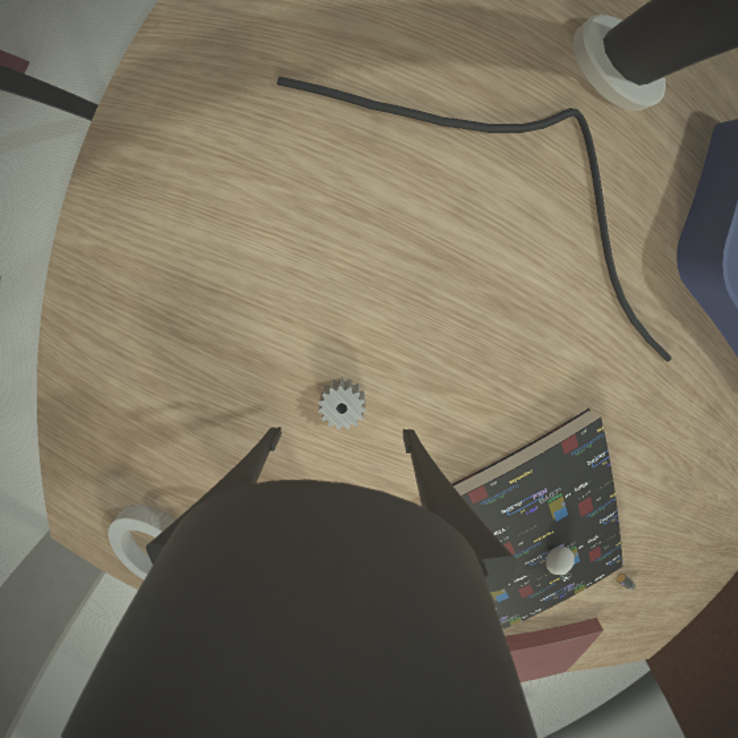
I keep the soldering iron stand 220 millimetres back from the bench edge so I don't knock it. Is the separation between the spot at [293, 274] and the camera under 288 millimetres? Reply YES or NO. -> YES
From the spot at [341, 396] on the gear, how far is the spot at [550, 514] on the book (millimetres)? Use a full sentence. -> The segment joining the spot at [341, 396] on the gear and the spot at [550, 514] on the book has a length of 219 millimetres.
